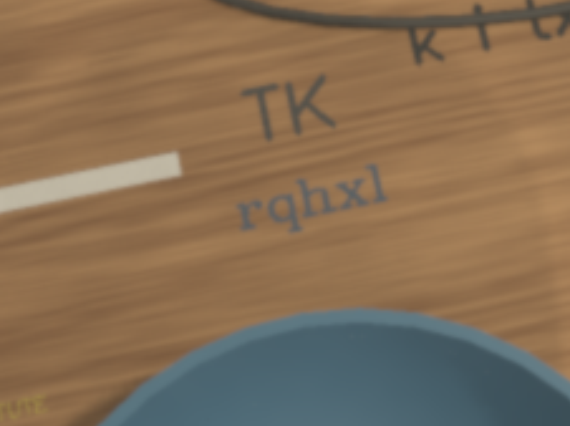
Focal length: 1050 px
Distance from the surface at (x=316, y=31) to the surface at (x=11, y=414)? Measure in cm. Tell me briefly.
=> About 13.2cm, straight-line.
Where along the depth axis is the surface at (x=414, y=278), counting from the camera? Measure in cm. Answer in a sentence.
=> The depth is 27.4cm.
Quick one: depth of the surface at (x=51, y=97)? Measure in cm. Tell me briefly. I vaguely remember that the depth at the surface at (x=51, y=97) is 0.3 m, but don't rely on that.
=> 30.2cm, roughly.
